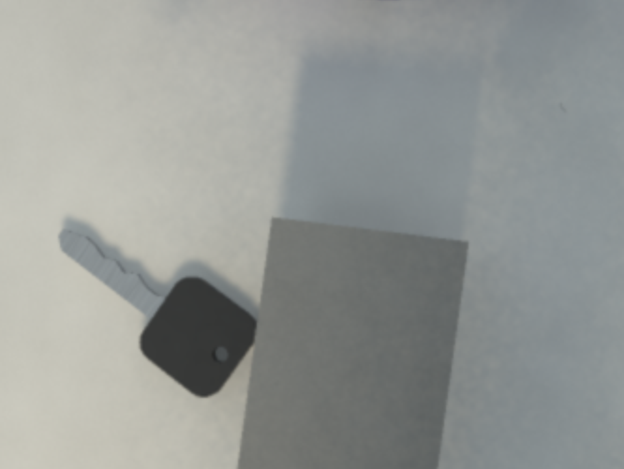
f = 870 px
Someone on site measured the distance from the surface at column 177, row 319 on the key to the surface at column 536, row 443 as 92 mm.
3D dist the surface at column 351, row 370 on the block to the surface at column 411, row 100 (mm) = 74
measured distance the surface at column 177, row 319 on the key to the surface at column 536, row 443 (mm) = 92
